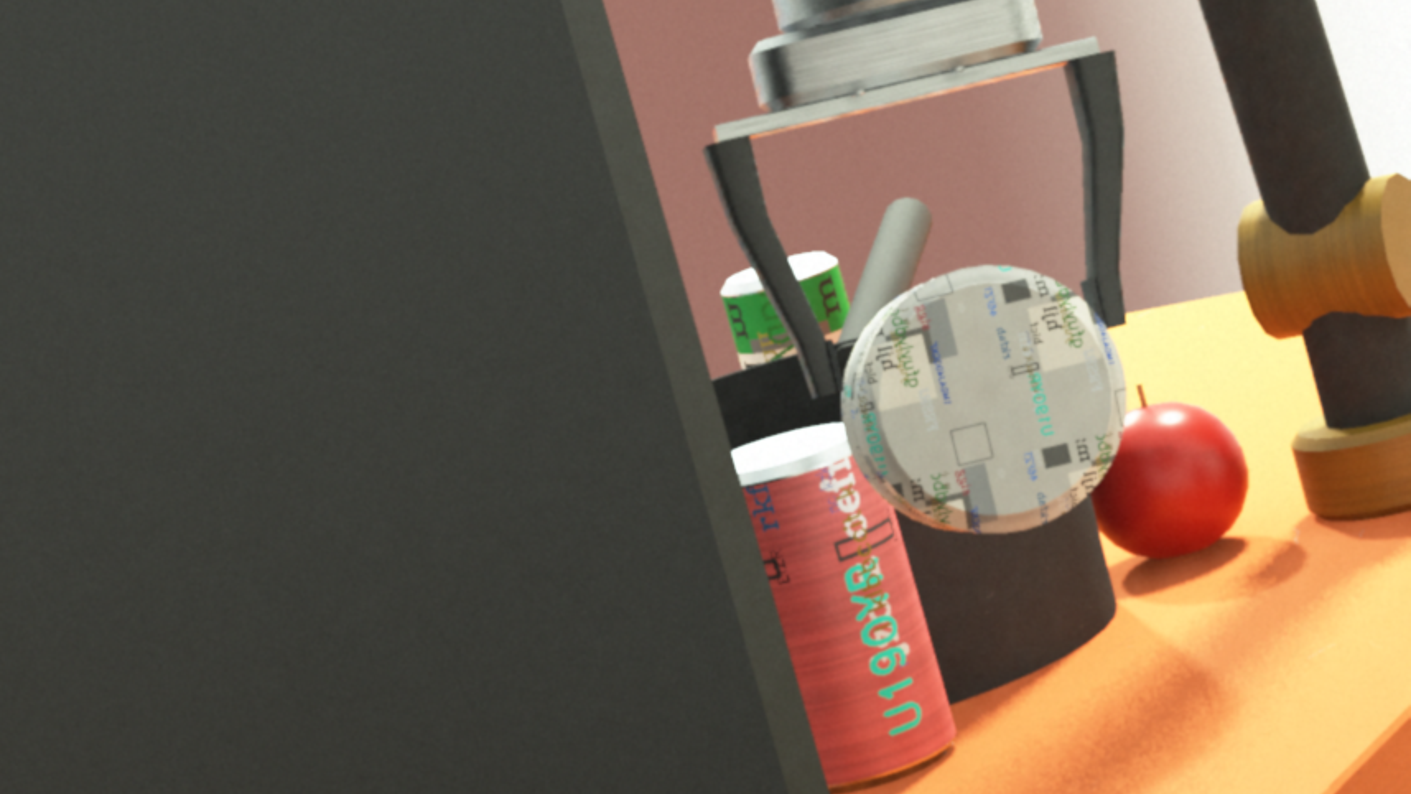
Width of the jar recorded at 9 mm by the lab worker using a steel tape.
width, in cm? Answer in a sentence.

It looks closer to 9 cm, so I'd double-check that 9 mm.

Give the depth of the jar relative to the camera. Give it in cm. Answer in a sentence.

The jar sits about 150 cm away.

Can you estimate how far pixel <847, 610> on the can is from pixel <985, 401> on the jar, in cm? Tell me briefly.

Roughly 15 cm.

